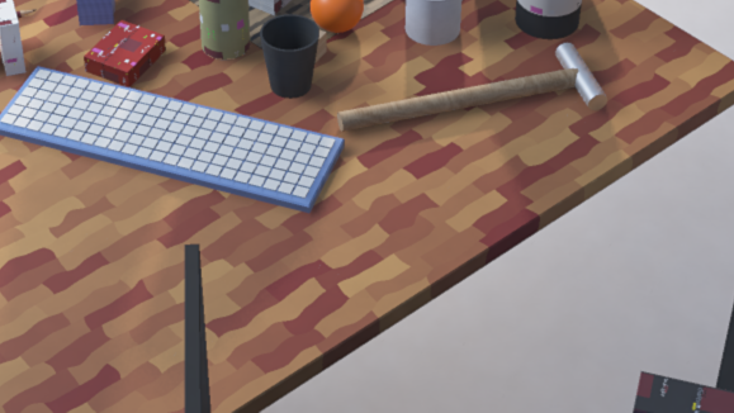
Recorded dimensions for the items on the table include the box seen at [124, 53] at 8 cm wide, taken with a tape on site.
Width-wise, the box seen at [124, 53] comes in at 8 cm.
